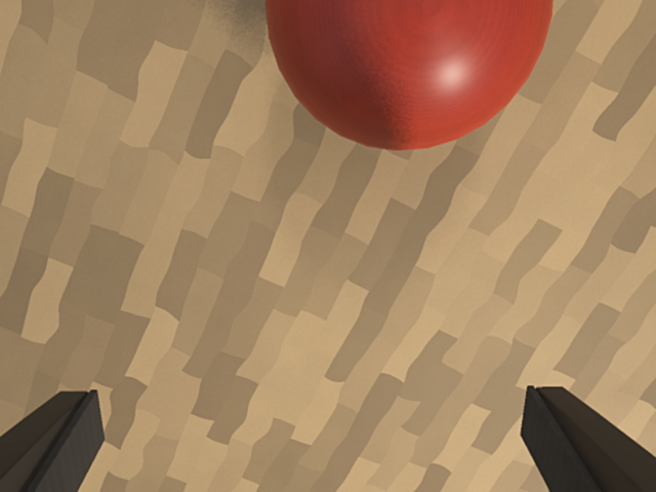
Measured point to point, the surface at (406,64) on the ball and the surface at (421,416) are 128 millimeters apart.
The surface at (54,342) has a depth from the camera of 176 millimeters.
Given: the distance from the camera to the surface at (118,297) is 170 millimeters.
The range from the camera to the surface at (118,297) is 170 millimeters.
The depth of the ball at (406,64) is 95 millimeters.
